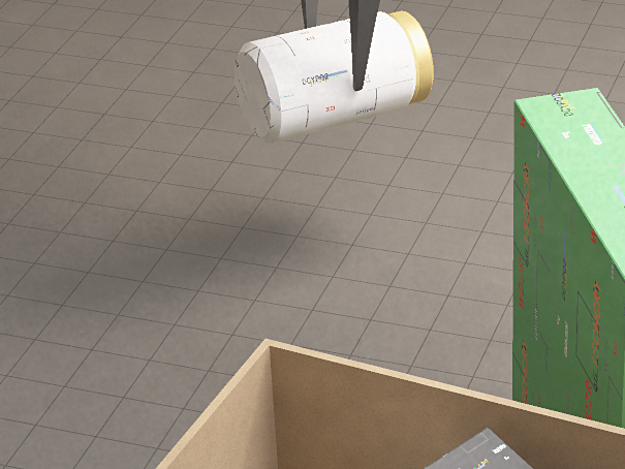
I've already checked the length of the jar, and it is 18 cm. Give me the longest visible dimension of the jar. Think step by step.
Actual size ≈ 18.0 cm (given)
No estimate is needed, so the answer is 18.0 cm.
